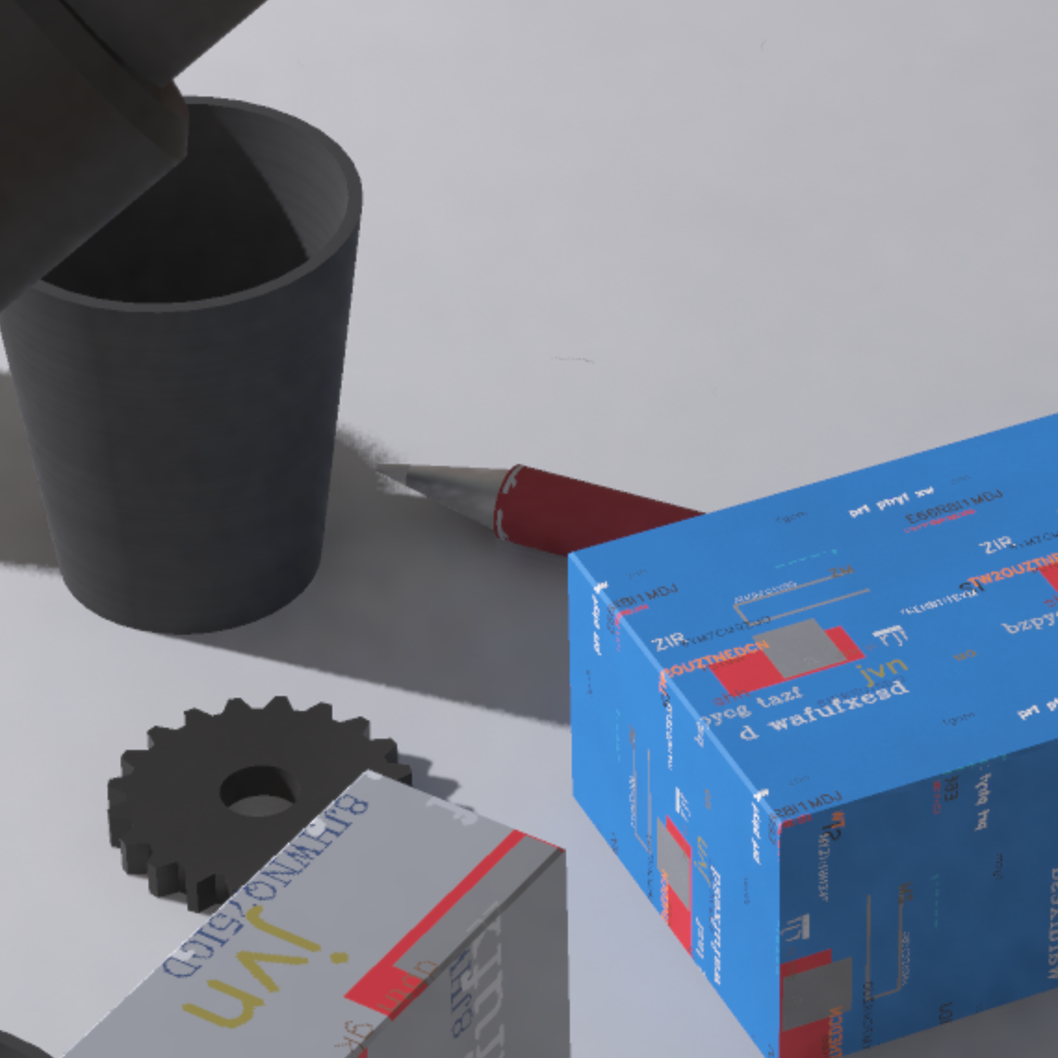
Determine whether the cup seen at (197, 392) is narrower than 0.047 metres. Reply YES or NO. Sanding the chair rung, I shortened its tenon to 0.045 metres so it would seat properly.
NO.
